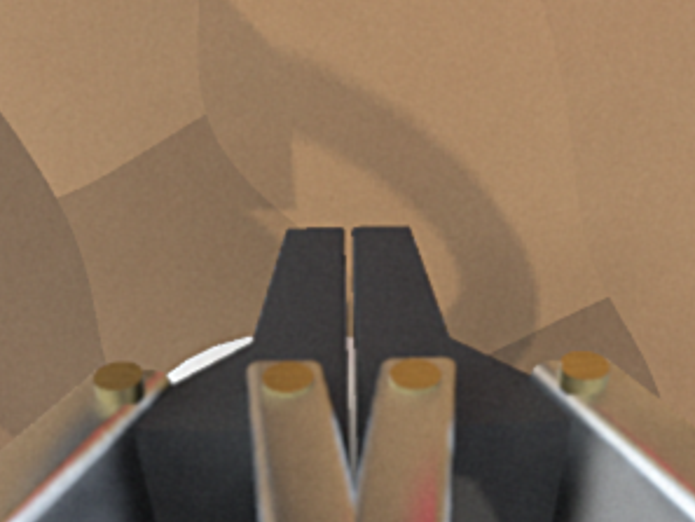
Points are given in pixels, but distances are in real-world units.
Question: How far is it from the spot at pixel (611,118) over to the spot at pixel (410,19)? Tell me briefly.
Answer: Looks like 1.3 inches.

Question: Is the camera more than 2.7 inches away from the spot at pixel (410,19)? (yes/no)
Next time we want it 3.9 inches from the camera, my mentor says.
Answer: yes

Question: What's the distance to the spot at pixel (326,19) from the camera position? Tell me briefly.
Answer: Close to 4.1 inches.

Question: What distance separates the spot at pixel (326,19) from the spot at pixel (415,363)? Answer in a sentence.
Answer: My estimate is 2.3 inches.

